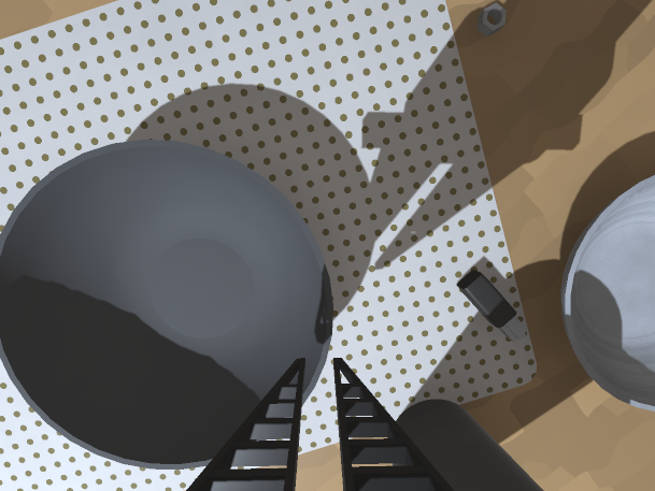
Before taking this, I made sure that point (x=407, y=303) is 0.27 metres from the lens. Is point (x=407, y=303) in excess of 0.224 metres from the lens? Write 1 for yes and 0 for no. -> 1
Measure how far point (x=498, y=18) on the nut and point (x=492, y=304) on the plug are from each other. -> 0.227 metres
